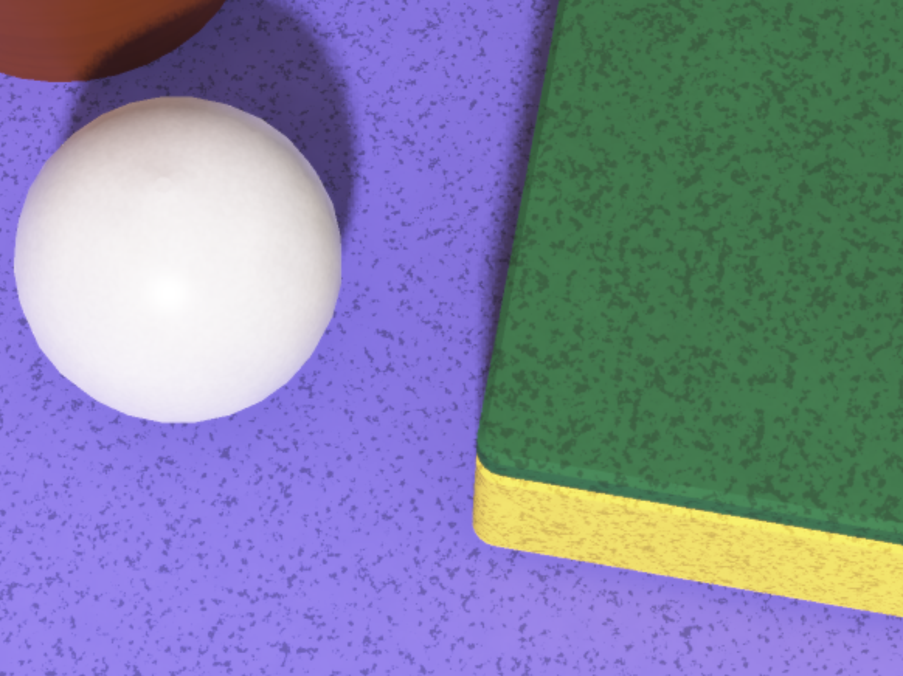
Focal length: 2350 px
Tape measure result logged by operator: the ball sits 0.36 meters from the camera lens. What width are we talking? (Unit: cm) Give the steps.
Distance from the camera ≈ 36.0 cm, as given
Endpoints: (14, 259), (340, 259)
Apparent span = 340 − 14 = 326 px
Actual span = distance from the camera × apparent span ÷ focal length = 36.0 × 326 ÷ 2350 = 5.0 cm
